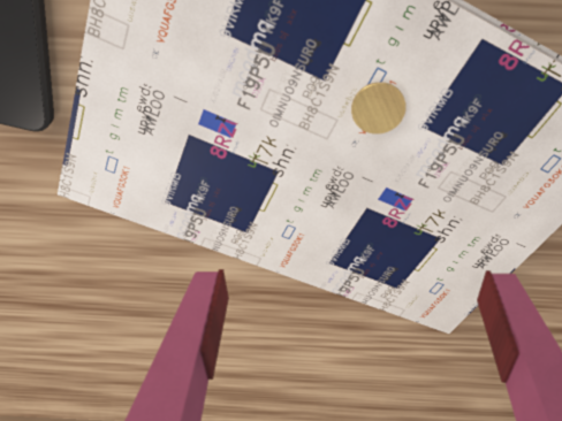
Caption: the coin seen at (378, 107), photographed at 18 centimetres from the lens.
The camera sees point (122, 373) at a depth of 32.6 centimetres.
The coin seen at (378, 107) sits 18 centimetres from the camera.
